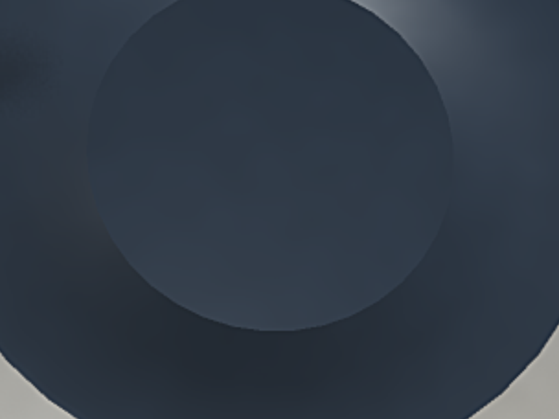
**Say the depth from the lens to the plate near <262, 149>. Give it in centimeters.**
25.9cm

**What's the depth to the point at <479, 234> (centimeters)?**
25.6cm

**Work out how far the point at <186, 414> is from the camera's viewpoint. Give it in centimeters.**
27.9cm

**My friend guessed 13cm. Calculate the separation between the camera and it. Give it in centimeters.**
27.9cm

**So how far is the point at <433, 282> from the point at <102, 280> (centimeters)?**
9.8cm

